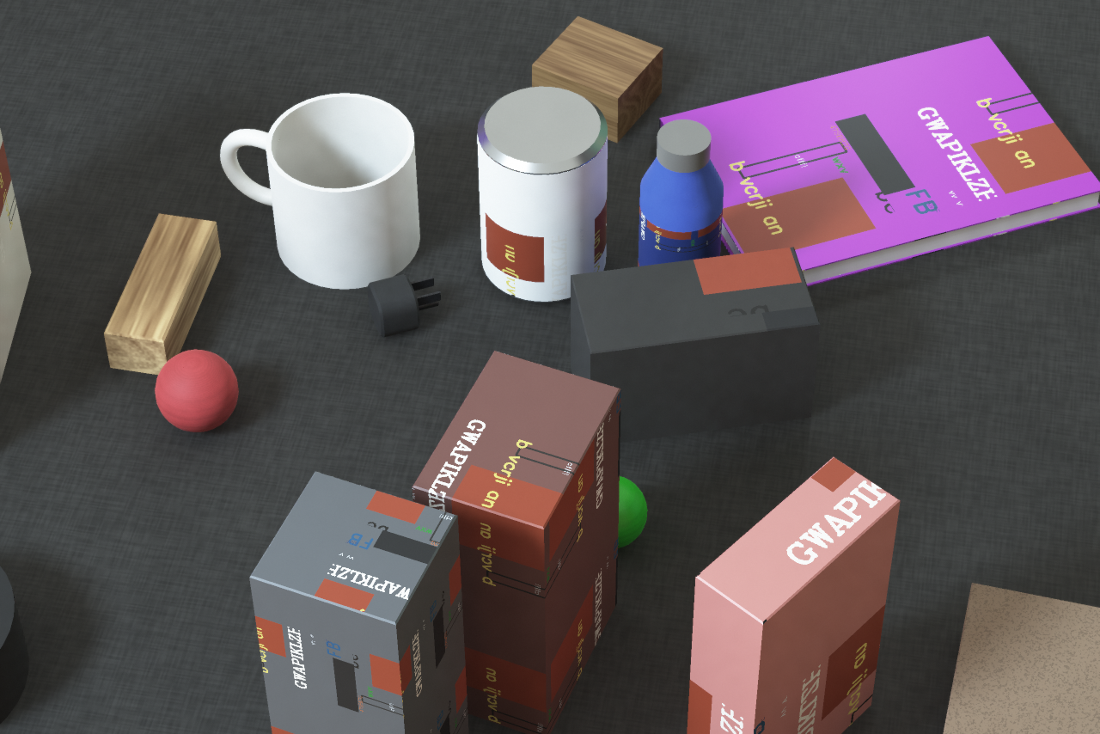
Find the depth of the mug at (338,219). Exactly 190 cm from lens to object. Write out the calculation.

Depth ~ 190.0 cm (from the question)
So the depth is 190.0 cm.
